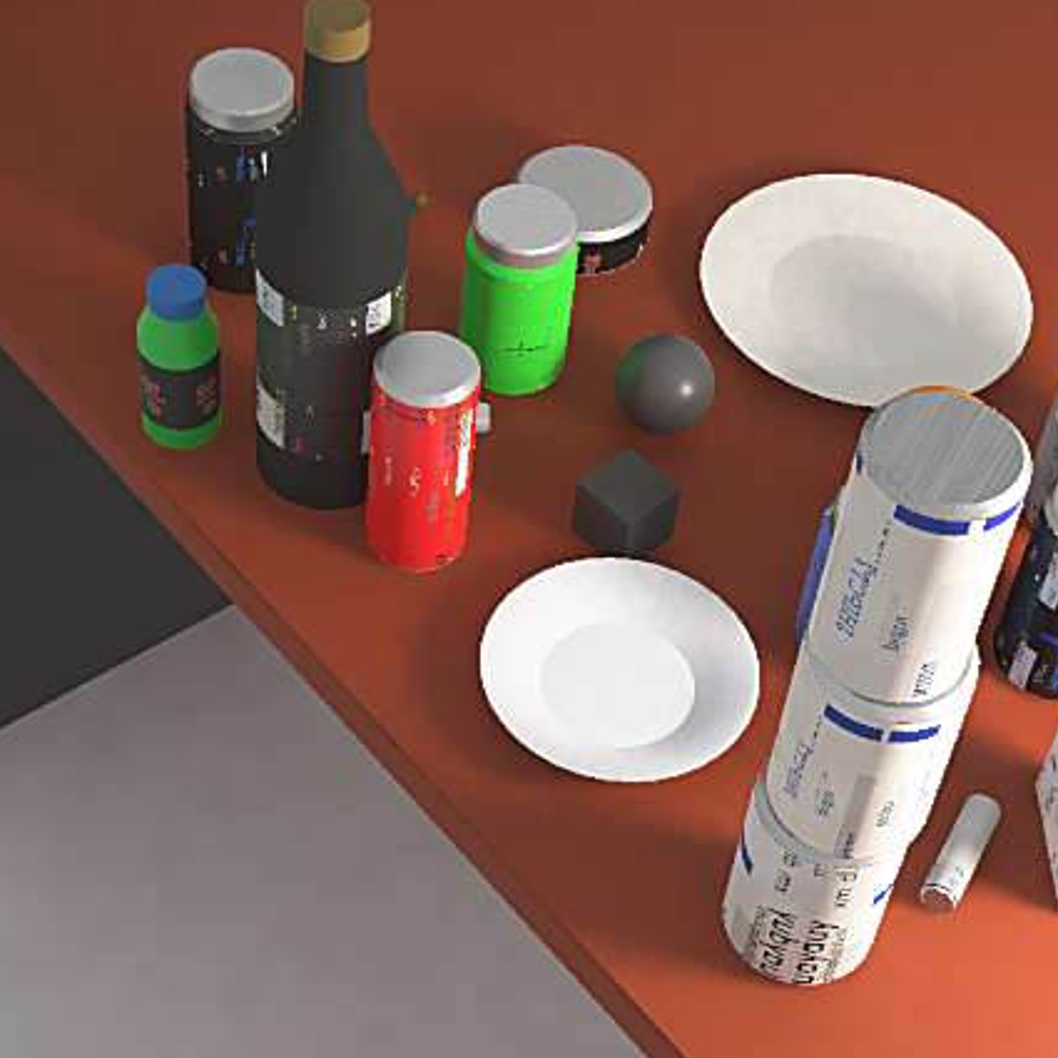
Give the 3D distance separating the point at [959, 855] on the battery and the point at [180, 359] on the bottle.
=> 0.478 m
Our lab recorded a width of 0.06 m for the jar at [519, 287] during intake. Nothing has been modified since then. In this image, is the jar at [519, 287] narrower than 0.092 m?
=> Yes
